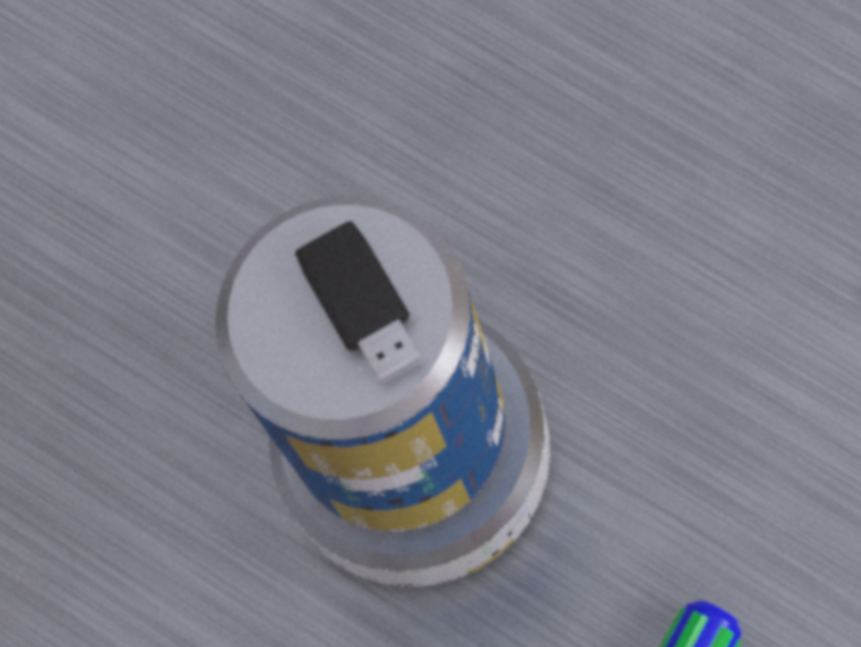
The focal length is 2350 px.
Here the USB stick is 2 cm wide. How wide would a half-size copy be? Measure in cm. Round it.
1 cm.

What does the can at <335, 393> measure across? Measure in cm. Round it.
7 cm.

